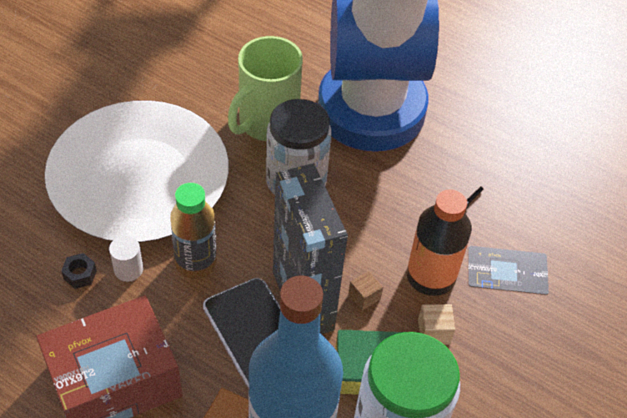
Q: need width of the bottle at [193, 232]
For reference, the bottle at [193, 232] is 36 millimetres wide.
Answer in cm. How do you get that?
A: True size = 3.6 cm (from the question)
Answer: 3.6 cm
